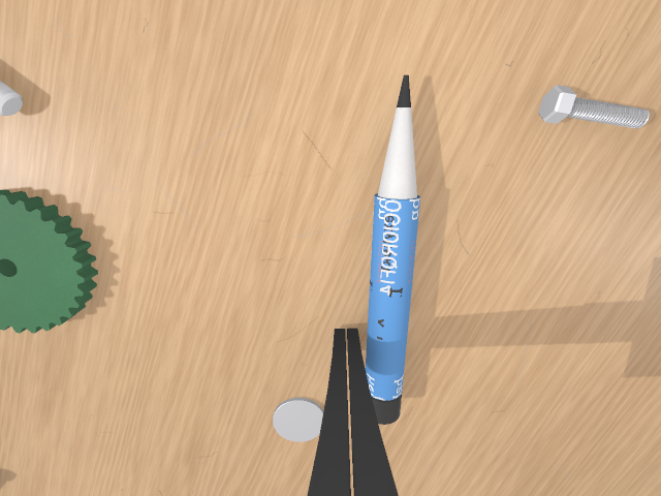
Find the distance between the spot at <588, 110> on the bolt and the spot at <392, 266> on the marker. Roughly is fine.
Approx. 8 centimetres.
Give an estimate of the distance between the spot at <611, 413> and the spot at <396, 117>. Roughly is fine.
Approx. 16 centimetres.
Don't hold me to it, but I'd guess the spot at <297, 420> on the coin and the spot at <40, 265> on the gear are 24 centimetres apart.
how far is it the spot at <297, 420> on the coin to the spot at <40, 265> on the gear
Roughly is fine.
Approx. 11 centimetres.
